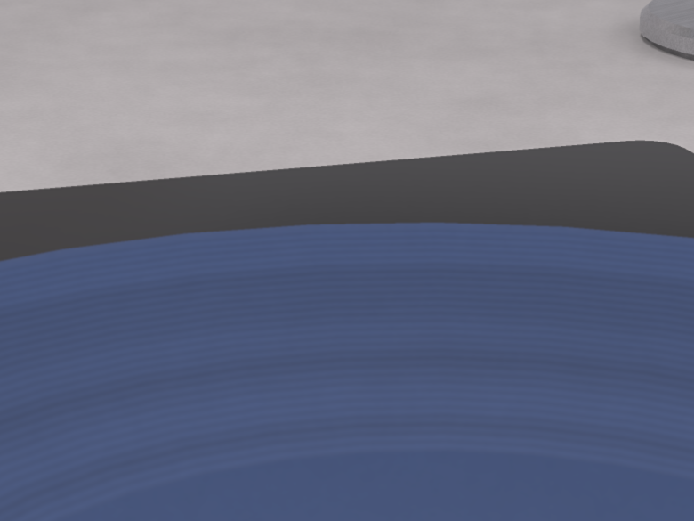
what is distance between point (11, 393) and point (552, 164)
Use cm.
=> I get 15.2cm.
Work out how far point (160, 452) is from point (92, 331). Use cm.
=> Roughly 2.5cm in a straight line.
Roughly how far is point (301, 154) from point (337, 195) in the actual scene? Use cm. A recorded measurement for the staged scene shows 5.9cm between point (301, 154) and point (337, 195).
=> That's given as 5.9cm.
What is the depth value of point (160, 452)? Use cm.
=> 25.9cm from the camera.
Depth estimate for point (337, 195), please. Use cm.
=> 36.3cm.
